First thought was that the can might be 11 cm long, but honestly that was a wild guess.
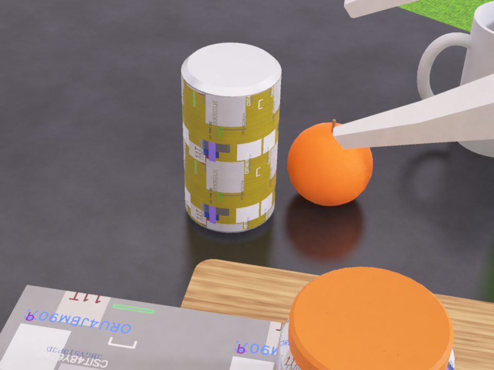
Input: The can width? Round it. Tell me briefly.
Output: Measured across, the can comes to 6 cm.
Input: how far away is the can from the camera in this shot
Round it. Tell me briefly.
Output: Relative to the camera, the can sits at a depth of 56 cm.
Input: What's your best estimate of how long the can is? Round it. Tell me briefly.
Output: The span of the can along its longest direction is 13 cm.
